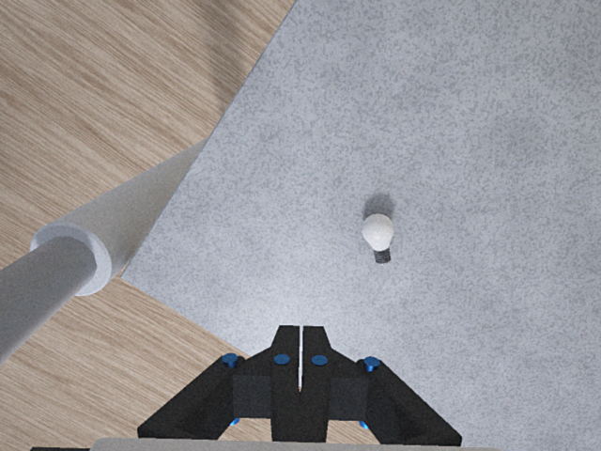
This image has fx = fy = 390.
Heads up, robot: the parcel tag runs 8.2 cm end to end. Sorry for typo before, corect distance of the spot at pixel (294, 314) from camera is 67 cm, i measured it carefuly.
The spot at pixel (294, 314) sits 67 cm from the camera.
